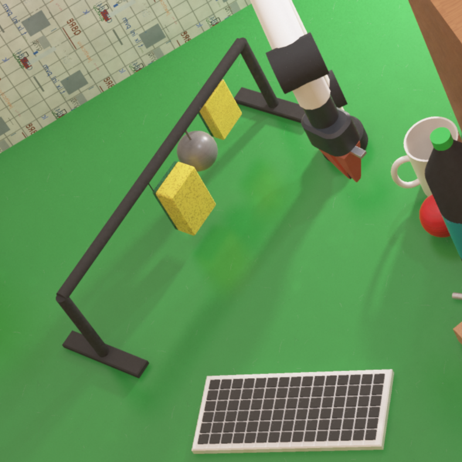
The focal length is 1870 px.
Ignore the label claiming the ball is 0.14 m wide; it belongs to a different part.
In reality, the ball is 0.07 m wide.
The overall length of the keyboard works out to 0.3 m.
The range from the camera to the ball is 3.01 m.
